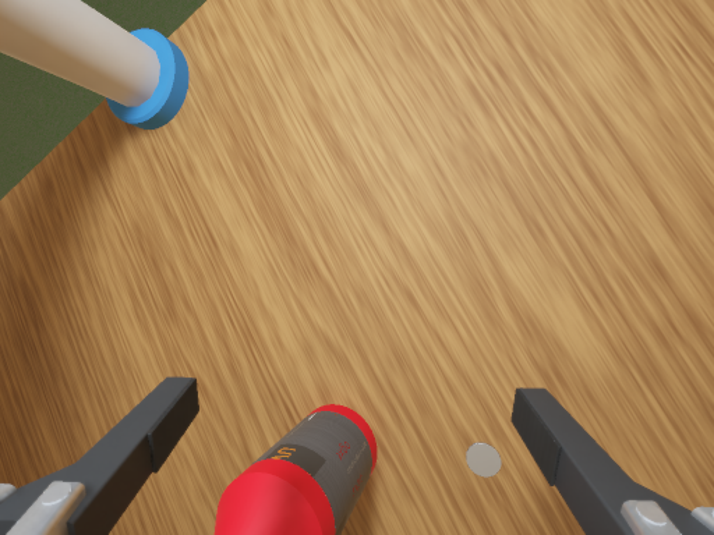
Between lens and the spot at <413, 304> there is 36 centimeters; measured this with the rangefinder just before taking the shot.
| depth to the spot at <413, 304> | 36 centimeters. |
